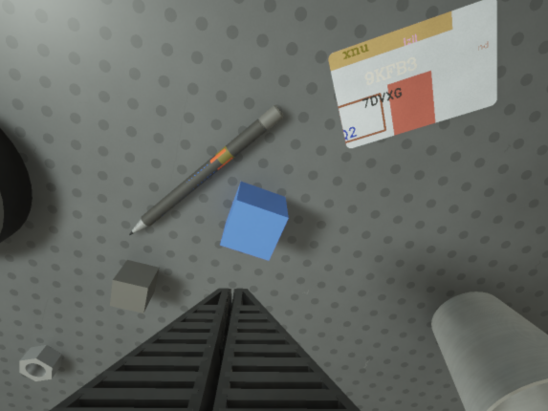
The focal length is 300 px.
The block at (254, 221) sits 6.8 inches from the camera.
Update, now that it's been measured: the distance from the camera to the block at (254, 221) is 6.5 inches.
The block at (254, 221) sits 6.5 inches from the camera.
